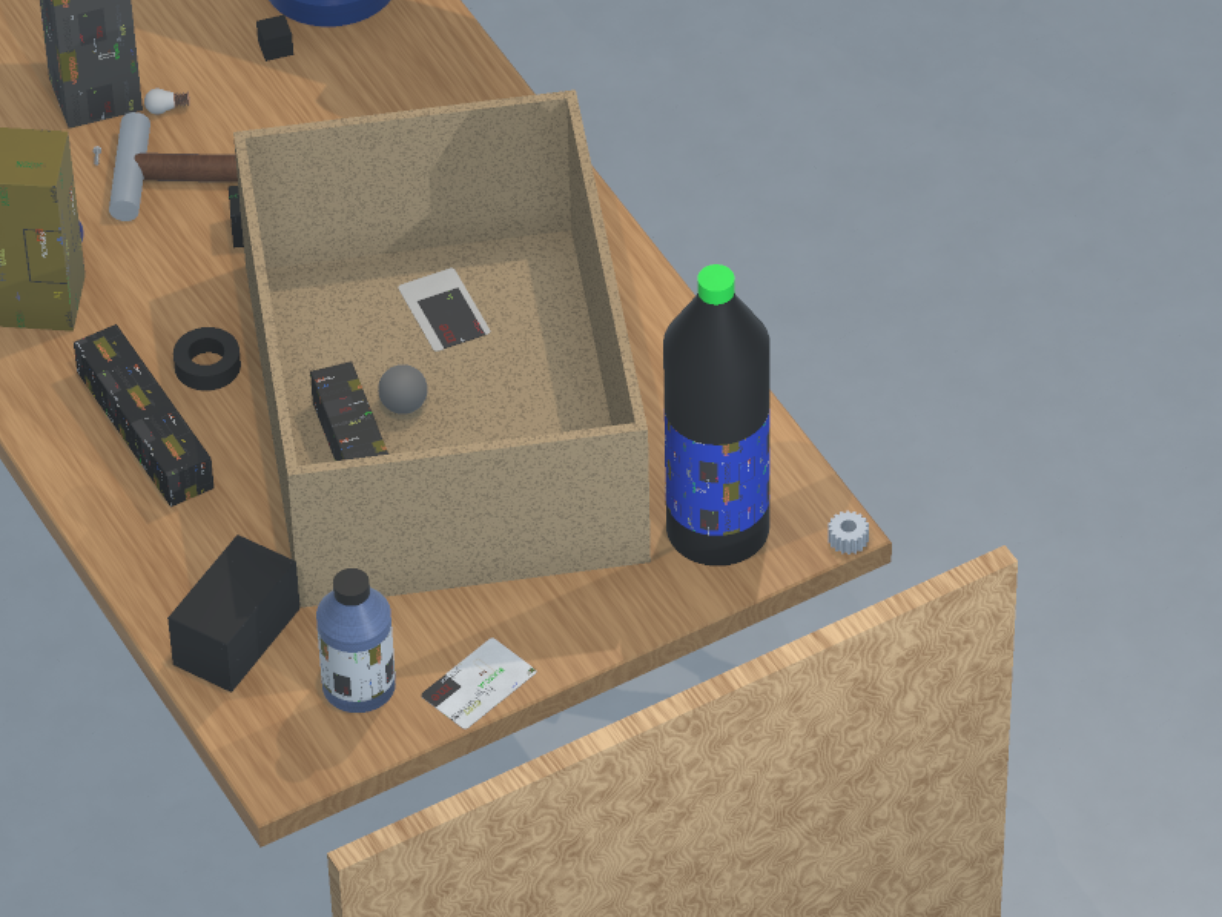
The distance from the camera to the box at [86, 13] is 544 centimeters.
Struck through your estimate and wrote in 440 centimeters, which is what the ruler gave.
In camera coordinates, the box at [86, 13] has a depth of 440 centimeters.
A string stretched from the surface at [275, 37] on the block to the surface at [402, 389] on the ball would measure 37 centimeters.
